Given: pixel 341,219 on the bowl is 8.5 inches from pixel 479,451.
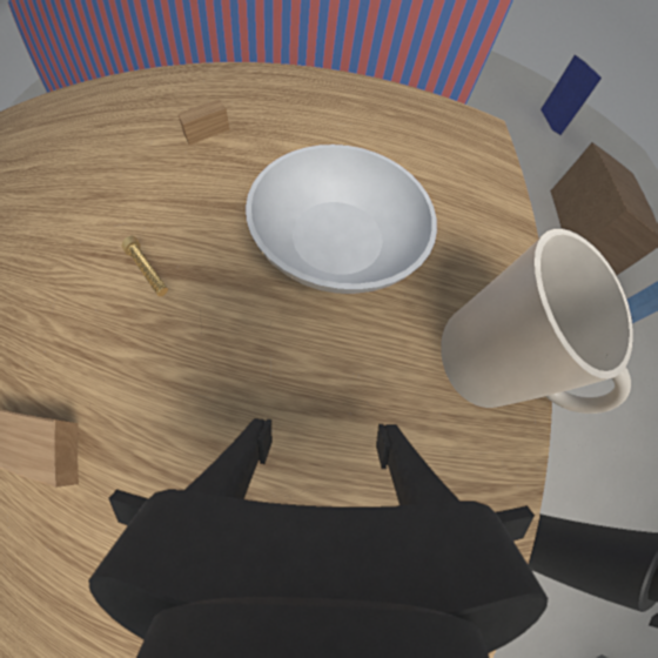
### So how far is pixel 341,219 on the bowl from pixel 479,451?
From what you told me, 8.5 inches.

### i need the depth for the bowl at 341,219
Depth: 9.8 inches.

